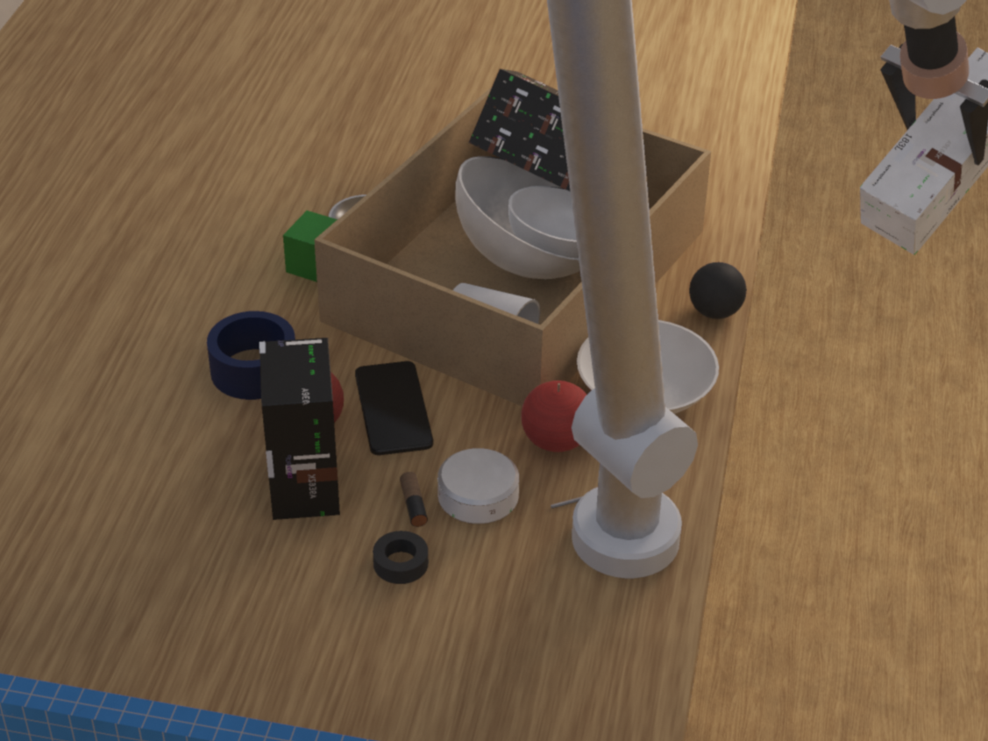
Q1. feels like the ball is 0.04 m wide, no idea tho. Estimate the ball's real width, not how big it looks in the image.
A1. About 0.07 m.

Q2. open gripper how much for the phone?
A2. About 0.07 m.

